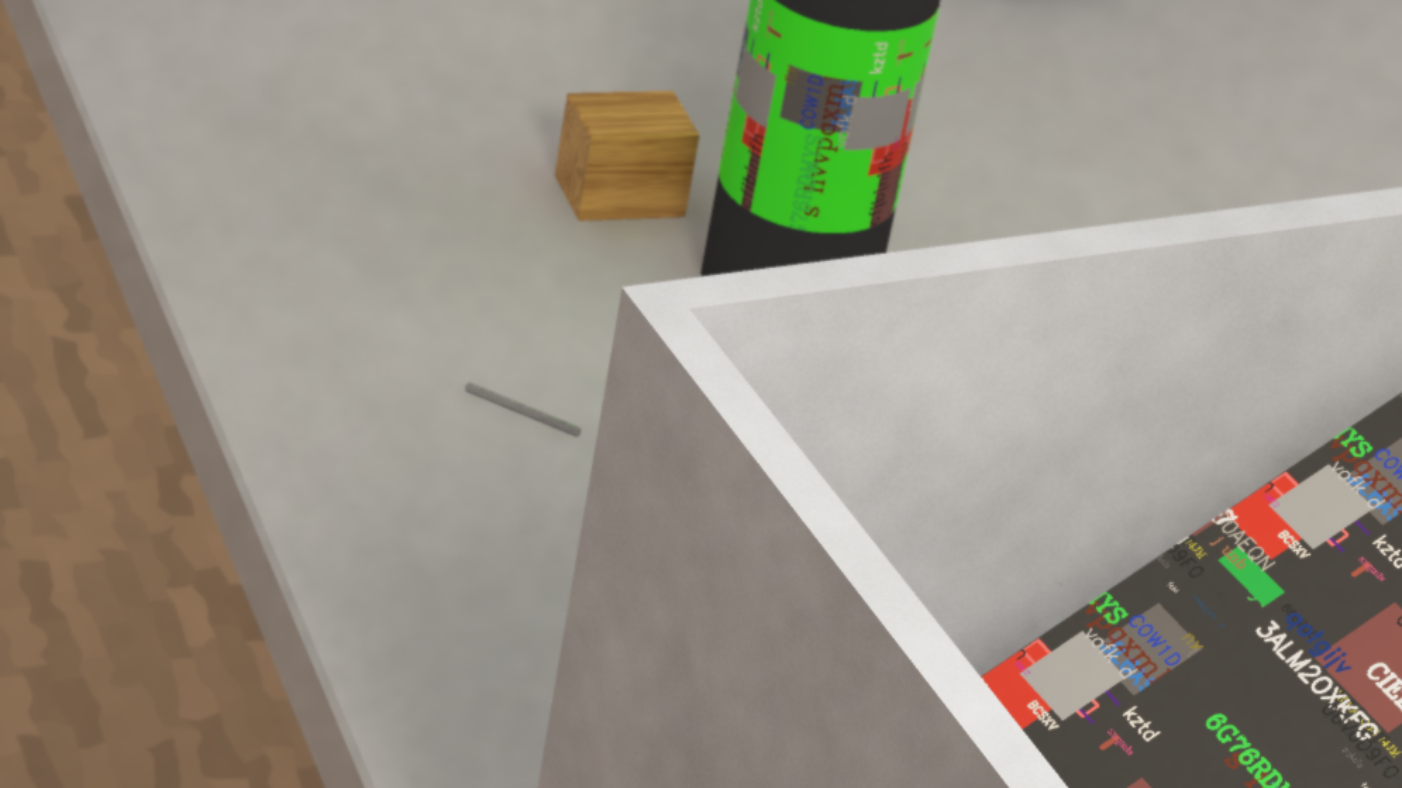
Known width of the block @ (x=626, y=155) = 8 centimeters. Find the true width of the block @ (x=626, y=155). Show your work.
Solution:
Actual size = 8.0 cm, as given
So the width is 8.0 cm.
